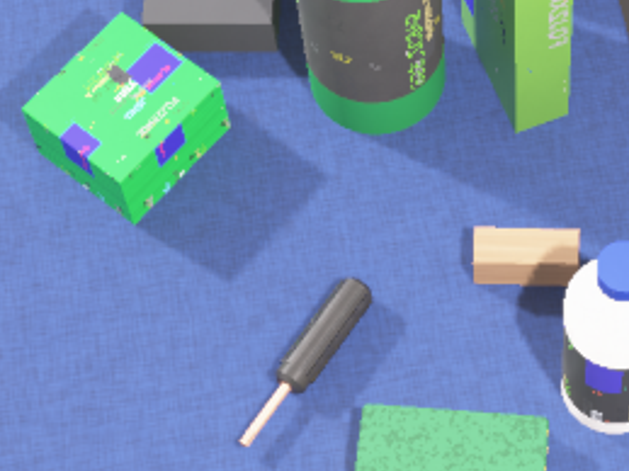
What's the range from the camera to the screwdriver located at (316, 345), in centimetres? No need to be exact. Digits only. 128
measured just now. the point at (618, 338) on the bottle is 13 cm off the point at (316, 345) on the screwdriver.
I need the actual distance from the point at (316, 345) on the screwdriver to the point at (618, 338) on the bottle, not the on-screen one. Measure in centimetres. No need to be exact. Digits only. 13
